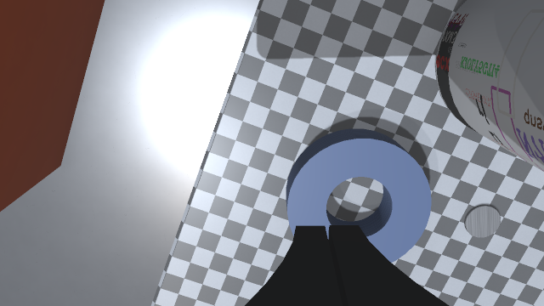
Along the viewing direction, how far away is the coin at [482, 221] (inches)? About 9.9 inches
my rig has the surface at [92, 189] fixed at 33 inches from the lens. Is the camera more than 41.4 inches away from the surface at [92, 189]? No
